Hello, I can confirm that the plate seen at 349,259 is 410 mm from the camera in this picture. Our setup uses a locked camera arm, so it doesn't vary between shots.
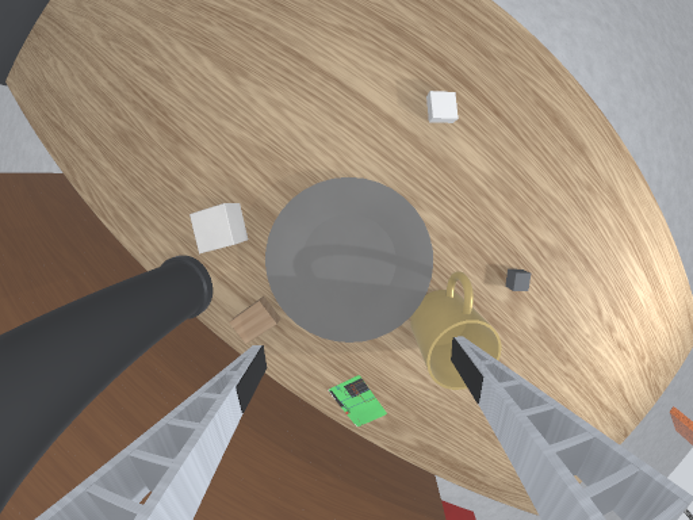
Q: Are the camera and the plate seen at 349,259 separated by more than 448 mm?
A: No
